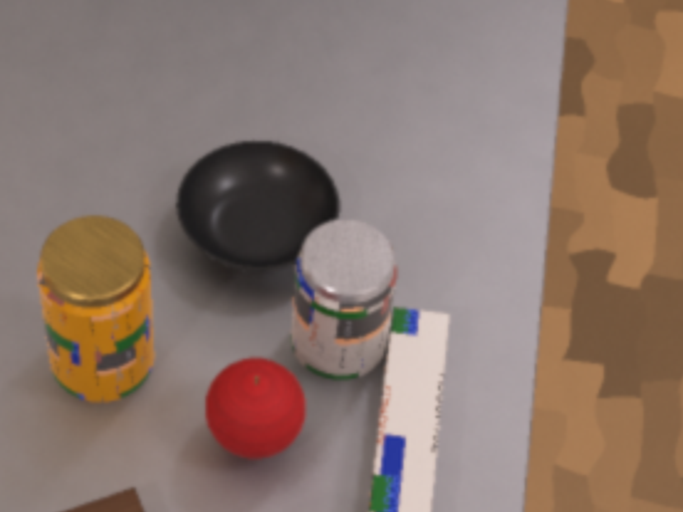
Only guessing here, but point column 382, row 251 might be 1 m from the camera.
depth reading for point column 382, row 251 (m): 1.31
